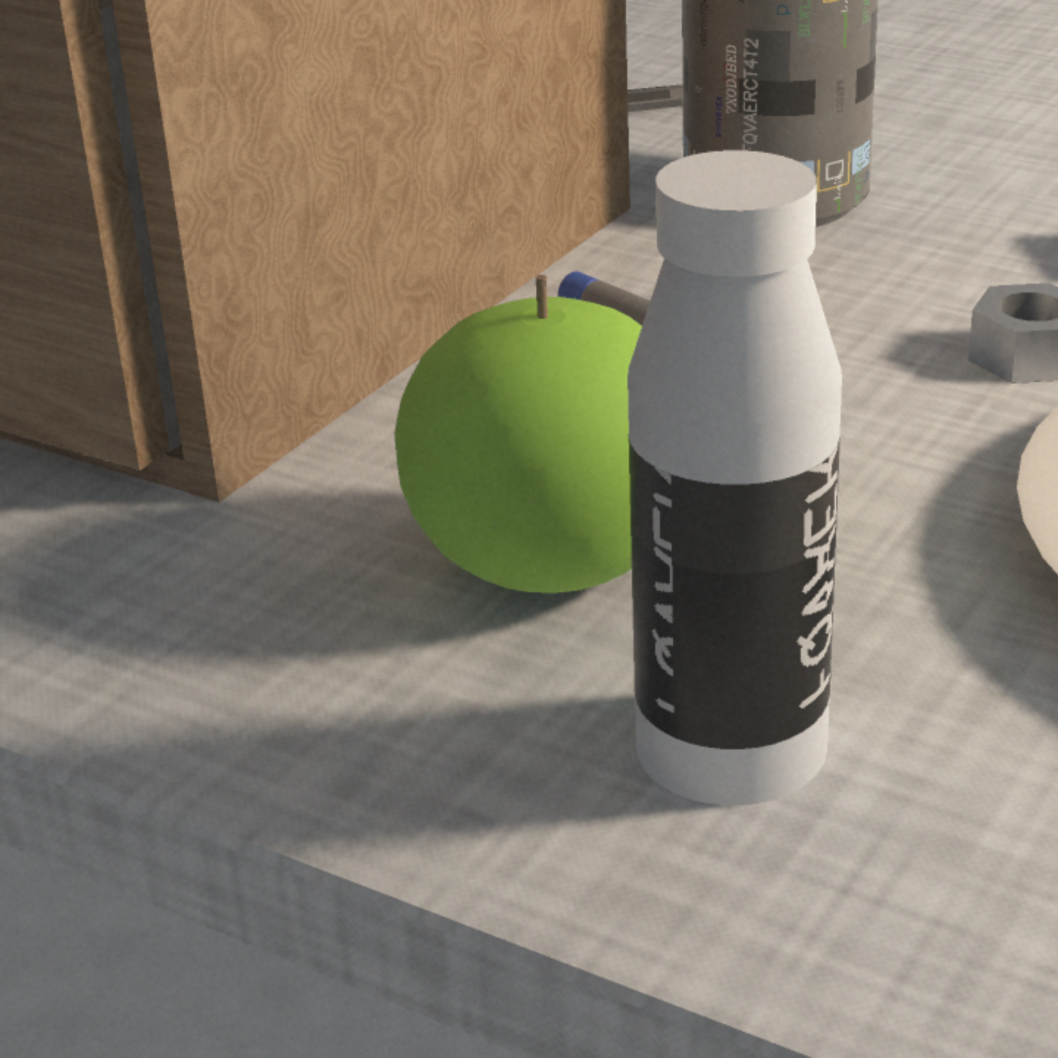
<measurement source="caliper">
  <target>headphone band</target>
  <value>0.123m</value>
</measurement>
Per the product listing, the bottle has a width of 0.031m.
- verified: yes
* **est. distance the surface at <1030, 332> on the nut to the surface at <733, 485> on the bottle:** 0.167m
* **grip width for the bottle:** 0.031m
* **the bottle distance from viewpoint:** 0.288m
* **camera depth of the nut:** 0.437m
